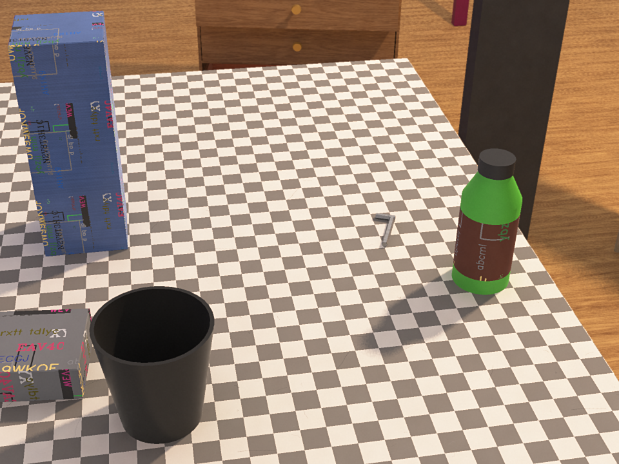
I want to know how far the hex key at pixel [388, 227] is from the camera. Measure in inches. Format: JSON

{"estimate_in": 35}

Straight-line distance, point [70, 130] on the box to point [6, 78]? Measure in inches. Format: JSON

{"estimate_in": 107.2}

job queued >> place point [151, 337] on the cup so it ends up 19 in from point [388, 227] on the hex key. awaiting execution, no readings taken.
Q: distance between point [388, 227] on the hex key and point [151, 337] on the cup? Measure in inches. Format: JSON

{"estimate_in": 11.4}

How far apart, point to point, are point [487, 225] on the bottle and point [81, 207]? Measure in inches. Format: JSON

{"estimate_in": 14.1}

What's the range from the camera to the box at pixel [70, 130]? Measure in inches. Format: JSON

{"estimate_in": 30.9}

